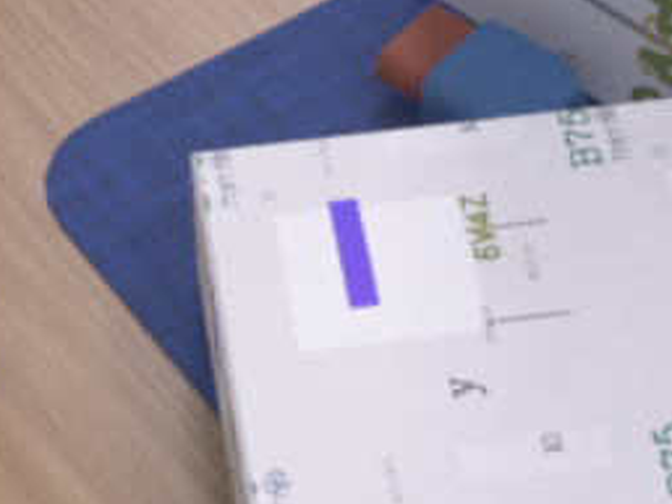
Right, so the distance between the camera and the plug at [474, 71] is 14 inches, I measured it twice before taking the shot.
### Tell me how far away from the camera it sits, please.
14 inches.

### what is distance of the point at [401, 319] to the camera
~12 inches.

